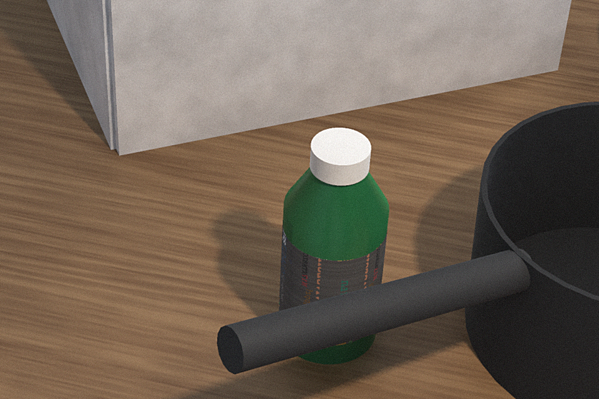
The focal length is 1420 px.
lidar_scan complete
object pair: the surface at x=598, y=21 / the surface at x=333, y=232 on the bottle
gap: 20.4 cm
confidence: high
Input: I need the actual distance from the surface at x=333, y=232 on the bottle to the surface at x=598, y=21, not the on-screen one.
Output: The vector from the surface at x=333, y=232 on the bottle to the surface at x=598, y=21 has a length of 20.4 cm.
